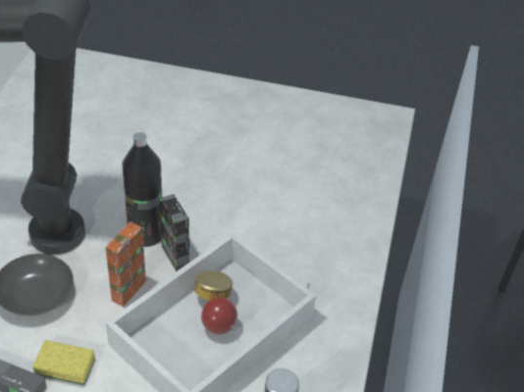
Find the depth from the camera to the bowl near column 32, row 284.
Around 1.91m.
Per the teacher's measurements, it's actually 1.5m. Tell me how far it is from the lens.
Depth: 1.5m.
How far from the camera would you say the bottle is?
1.46m from the camera.
